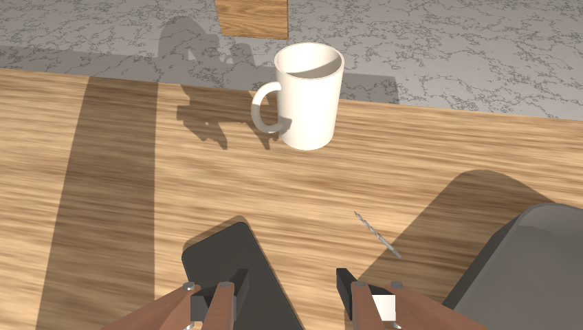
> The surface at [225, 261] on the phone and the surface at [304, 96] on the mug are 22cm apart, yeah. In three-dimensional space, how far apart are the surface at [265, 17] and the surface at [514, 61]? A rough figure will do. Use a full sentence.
Going straight from the surface at [265, 17] to the surface at [514, 61] covers 193cm.
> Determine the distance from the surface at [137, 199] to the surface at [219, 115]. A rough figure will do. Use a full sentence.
The surface at [137, 199] and the surface at [219, 115] are 19cm apart.
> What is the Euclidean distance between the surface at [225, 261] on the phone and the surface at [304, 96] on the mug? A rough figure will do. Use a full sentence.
From the surface at [225, 261] on the phone to the surface at [304, 96] on the mug it is 22cm.
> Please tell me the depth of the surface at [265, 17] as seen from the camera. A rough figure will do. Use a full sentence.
The surface at [265, 17] sits 214cm from the camera.
